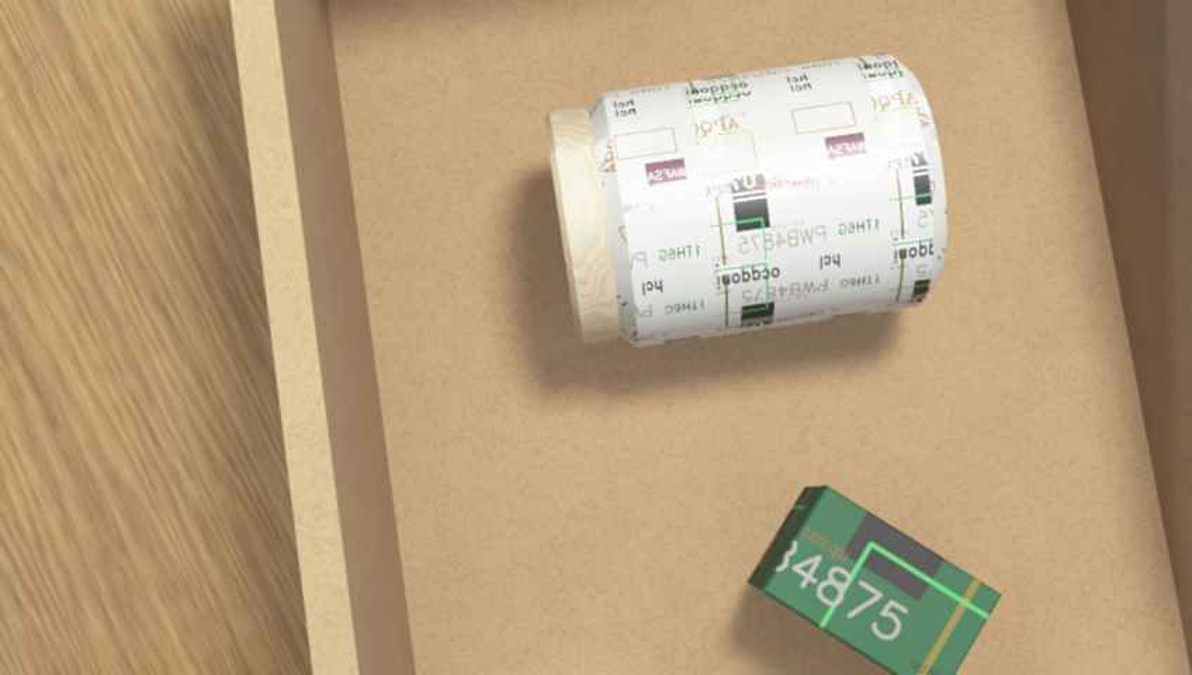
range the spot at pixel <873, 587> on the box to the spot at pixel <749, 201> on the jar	131 millimeters
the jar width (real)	83 millimeters
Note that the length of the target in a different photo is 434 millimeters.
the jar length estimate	121 millimeters
